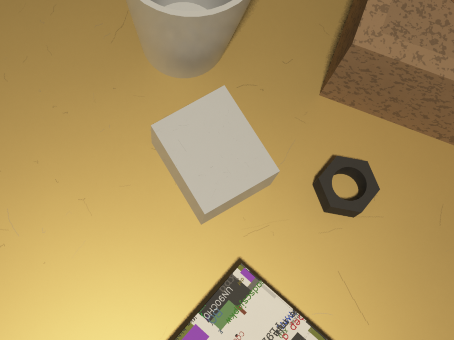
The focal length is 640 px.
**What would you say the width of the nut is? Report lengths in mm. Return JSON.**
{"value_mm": 32}

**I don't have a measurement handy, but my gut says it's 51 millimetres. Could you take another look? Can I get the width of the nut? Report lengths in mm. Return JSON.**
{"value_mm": 32}

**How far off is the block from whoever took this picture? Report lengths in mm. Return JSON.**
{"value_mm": 370}

